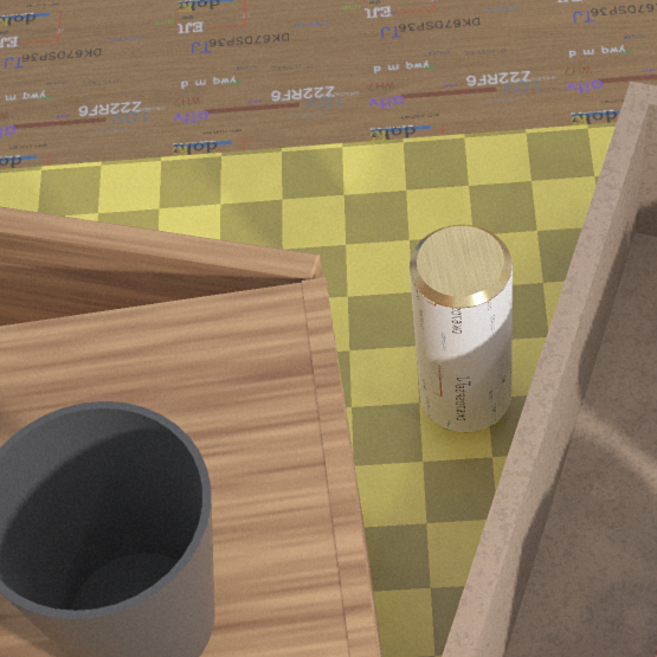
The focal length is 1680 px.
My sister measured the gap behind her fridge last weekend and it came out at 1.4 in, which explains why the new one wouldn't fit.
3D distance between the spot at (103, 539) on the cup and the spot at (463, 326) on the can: 10.9 in
